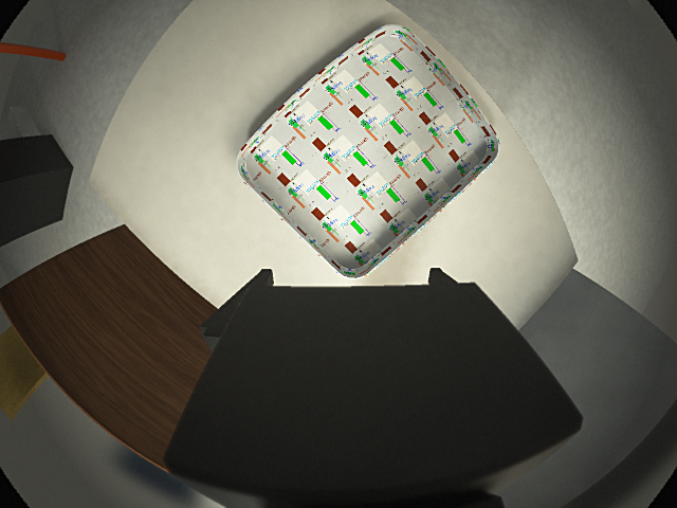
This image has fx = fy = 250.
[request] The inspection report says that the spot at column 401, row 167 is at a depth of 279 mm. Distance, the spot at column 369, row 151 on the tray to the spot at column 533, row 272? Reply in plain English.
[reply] I get 340 mm.
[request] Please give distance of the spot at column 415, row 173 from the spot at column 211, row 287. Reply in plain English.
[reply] It comes to 325 mm.
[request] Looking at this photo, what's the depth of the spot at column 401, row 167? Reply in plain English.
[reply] 279 mm from the camera.
